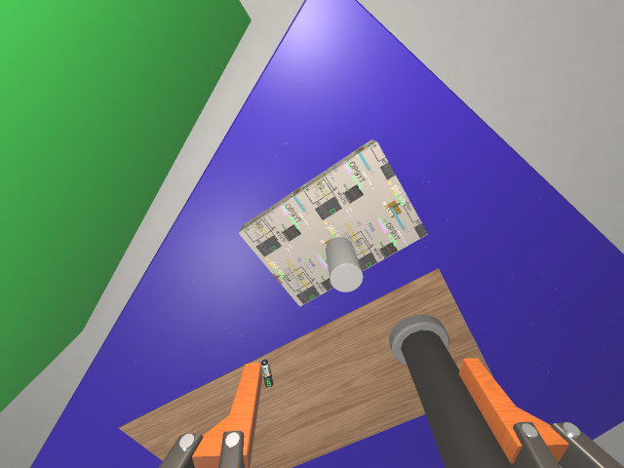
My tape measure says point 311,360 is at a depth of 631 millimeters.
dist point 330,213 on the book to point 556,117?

1769 millimeters.

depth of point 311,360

631 millimeters.

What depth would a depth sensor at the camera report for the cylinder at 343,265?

397 millimeters.

